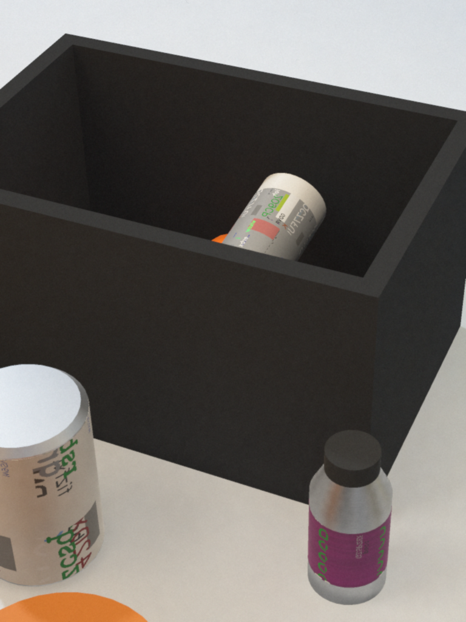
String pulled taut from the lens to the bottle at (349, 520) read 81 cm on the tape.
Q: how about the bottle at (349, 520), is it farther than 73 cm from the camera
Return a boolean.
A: true
